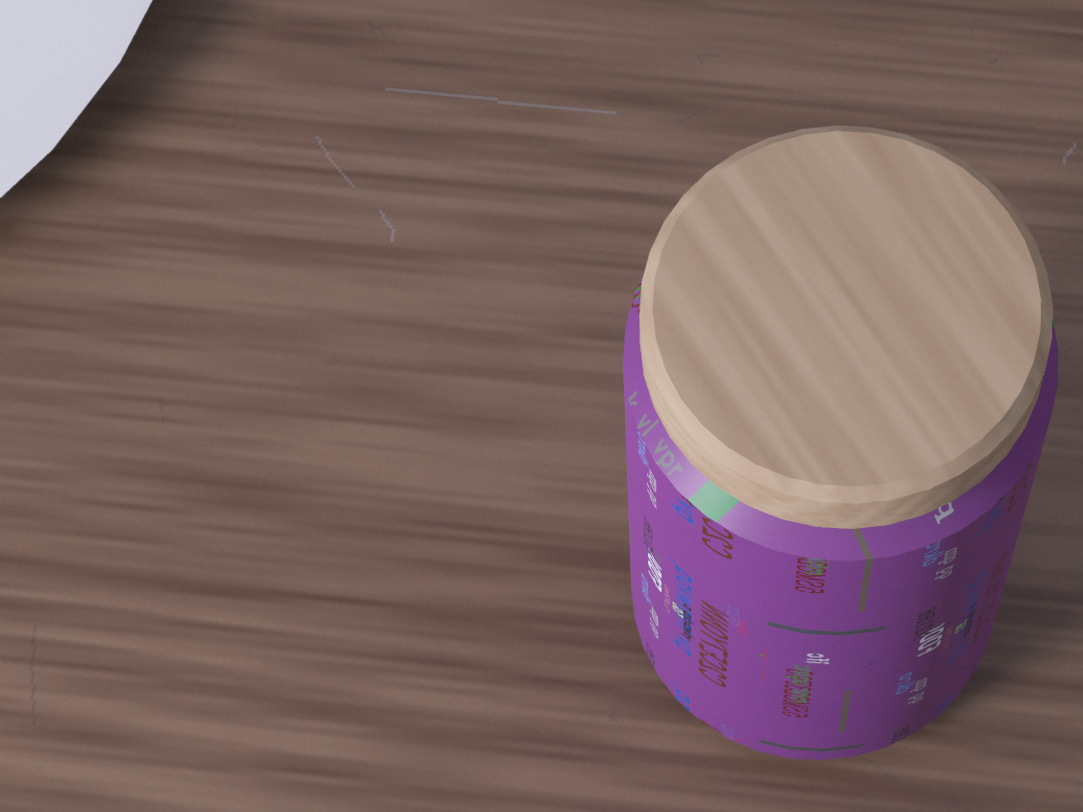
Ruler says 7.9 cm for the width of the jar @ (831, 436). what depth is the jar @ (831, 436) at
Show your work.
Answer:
Actual size = 7.9 cm (from the question)
Edges: (626, 442), (1043, 442)
Apparent size = 1043 - 626 = 417 px
Focal length: about 3370 px
Depth = focal length * actual size / apparent size = 3370 * 7.9 / 417 = 63.8 cm
